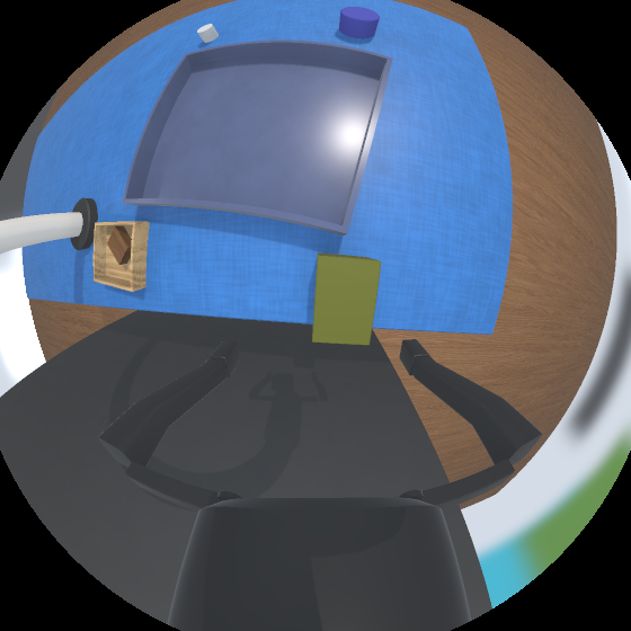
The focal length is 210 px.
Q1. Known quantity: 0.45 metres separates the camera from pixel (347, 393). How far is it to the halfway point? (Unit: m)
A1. That comes to 0.225 metres.

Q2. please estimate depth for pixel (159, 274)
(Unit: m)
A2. The depth of pixel (159, 274) is 0.186 metres.

